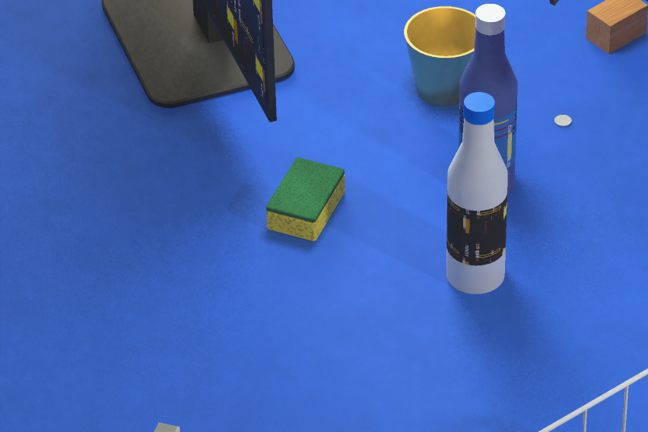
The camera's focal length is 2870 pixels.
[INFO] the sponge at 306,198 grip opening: 0.06 metres.
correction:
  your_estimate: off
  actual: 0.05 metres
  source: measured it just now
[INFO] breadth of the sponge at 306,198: 0.05 metres.
